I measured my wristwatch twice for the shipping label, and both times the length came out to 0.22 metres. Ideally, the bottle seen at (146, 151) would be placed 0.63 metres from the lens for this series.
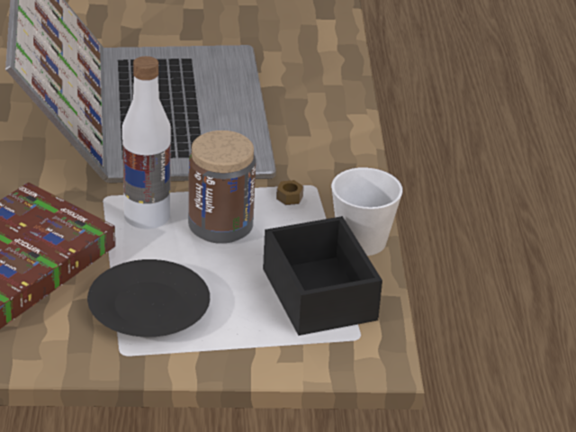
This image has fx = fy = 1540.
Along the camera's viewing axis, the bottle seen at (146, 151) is 1.91 metres out.
